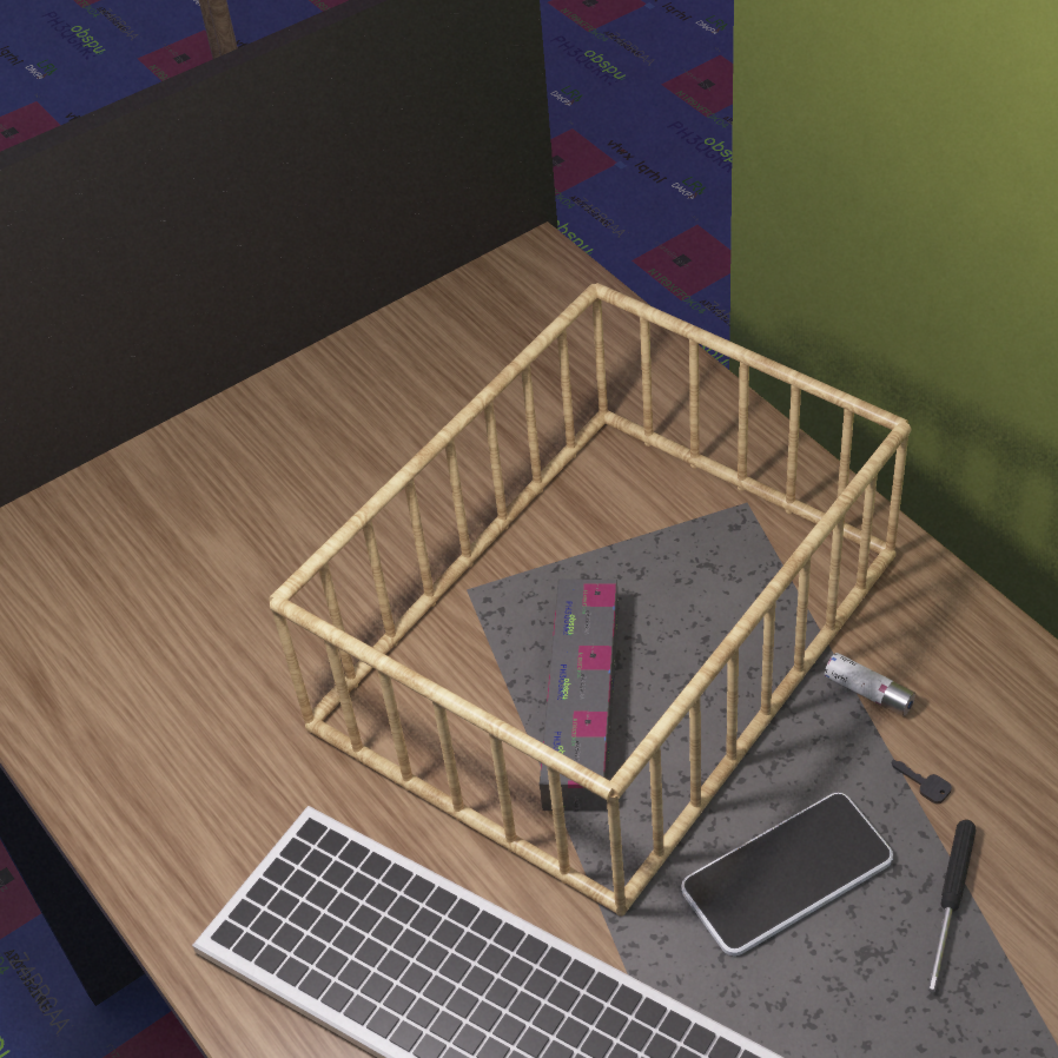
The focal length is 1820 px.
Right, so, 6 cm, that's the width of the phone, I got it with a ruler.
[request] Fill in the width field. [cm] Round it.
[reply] 6
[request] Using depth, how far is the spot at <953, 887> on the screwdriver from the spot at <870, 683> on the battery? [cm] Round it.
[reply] 16
